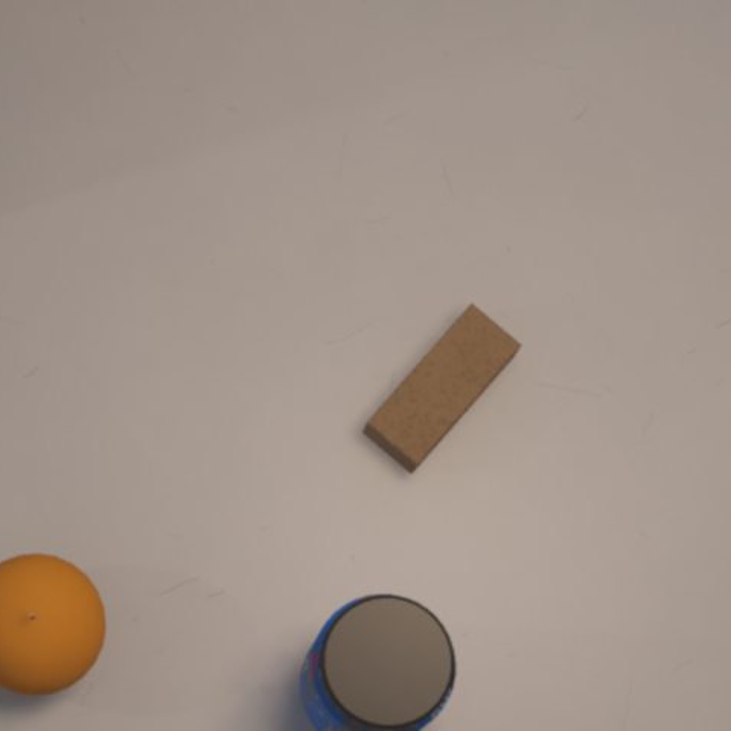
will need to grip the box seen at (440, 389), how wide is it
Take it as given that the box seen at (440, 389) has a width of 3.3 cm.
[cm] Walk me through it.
True size ≈ 3.3 cm (given)
Answer: 3.3 cm
